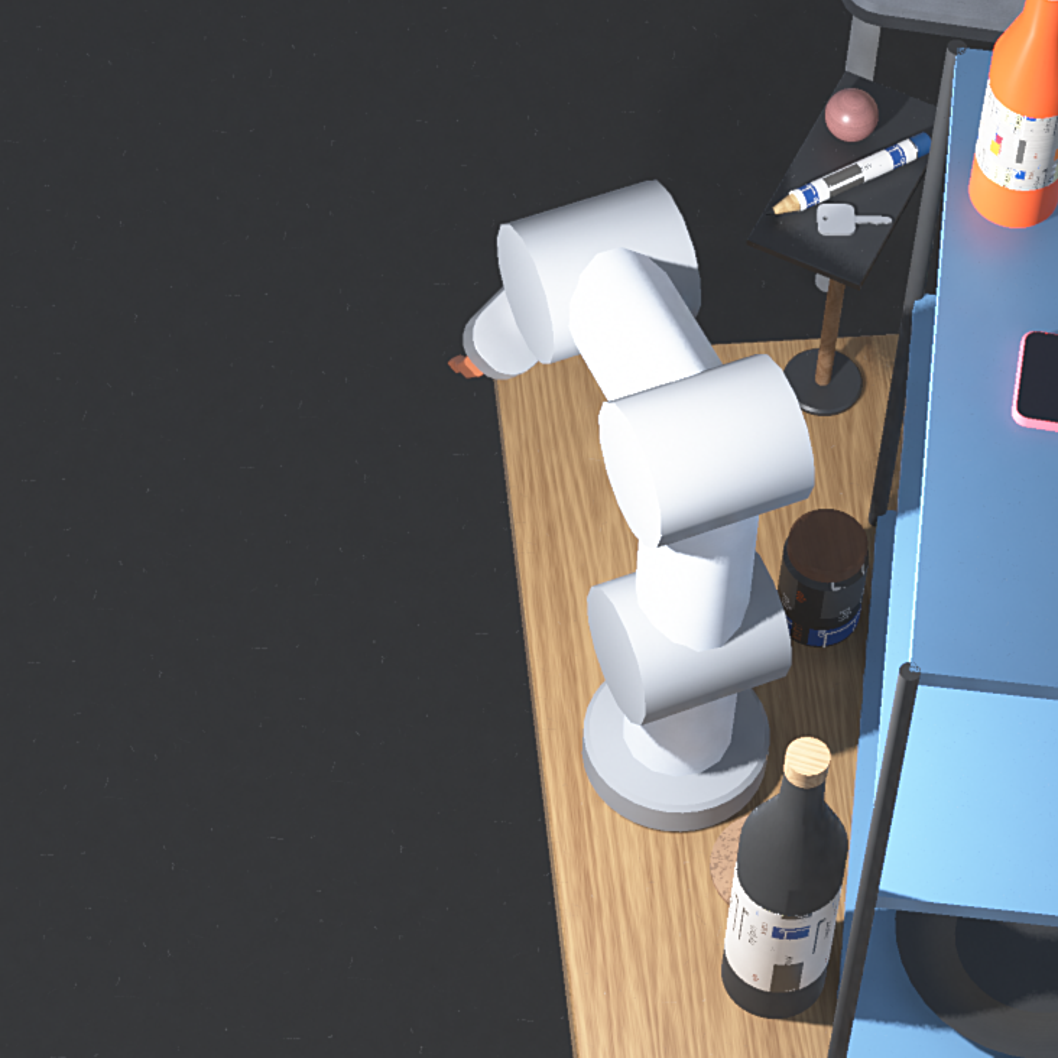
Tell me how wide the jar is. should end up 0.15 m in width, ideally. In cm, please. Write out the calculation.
Distance from the camera ≈ 361.6 cm
Edges: (781, 572), (862, 583)
Apparent span = √((862 − 781)² + (583 − 572)²) = 82 px
Focal length ≈ 4850 px
True span = distance from the camera × apparent span ÷ focal length = 361.6 × 82 ÷ 4850 = 6.1 cm
